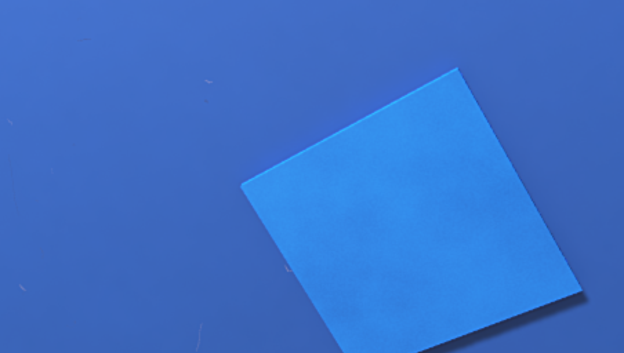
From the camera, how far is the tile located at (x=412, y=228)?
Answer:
0.29 m
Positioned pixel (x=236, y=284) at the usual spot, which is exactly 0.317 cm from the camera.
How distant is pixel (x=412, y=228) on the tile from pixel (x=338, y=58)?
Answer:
0.072 m
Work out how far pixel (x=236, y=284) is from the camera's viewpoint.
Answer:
I think there's been a mix-up: it looks like 0.317 m, not 0.317 cm.
